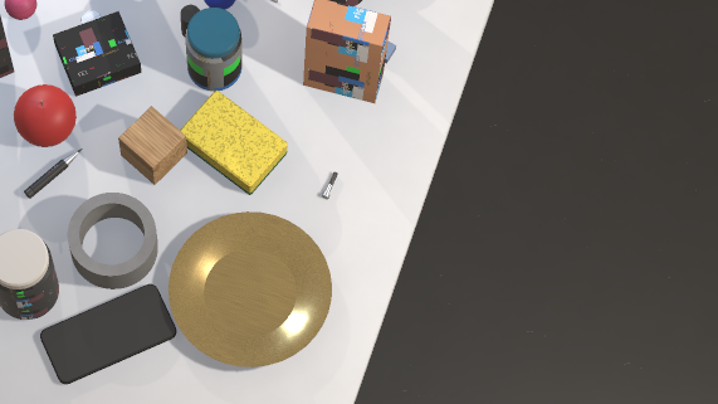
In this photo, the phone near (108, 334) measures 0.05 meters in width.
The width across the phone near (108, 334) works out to 0.05 meters.
